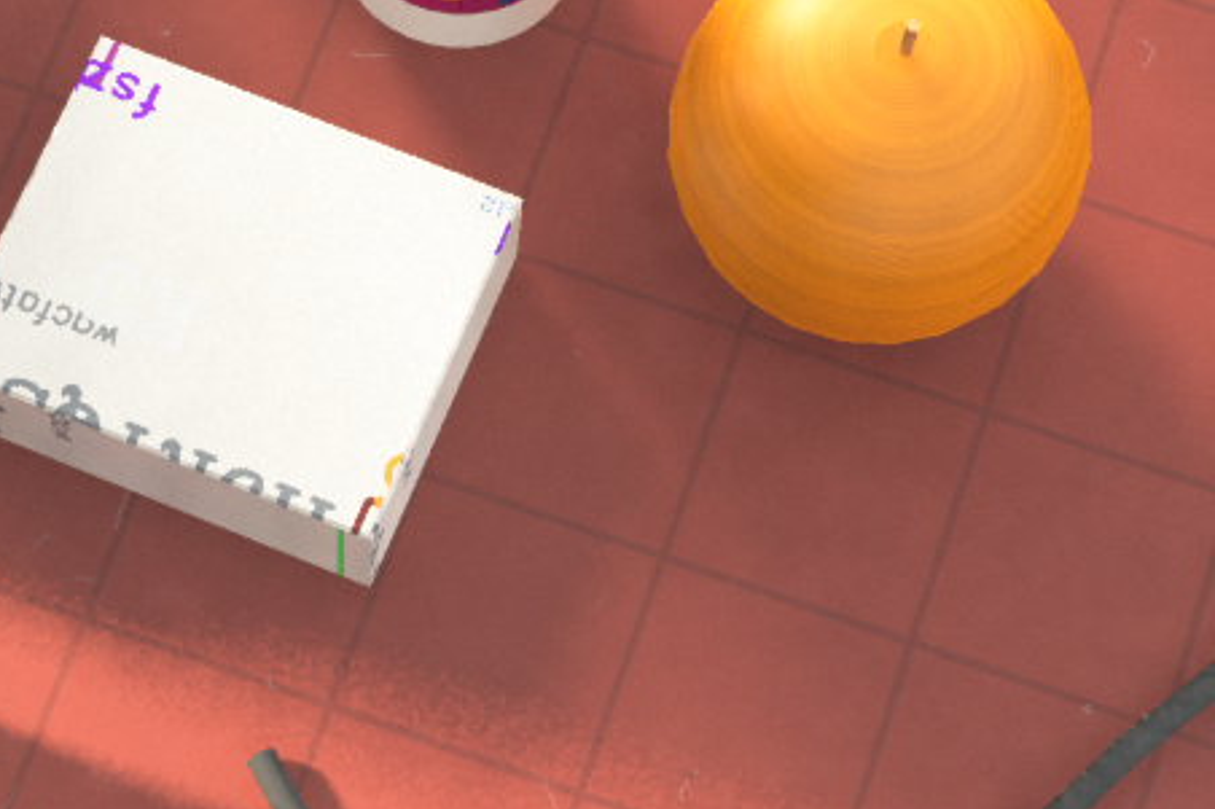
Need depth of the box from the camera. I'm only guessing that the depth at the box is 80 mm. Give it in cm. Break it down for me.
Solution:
True size ≈ 9.0 cm
Edges: (12, 217), (453, 396)
Apparent size = √((453 − 12)² + (396 − 217)²) = 476 px
Focal length ≈ 3700 px
Distance = focal length × true size / apparent size = 3700 × 9.0 / 476 = 70.0 cm
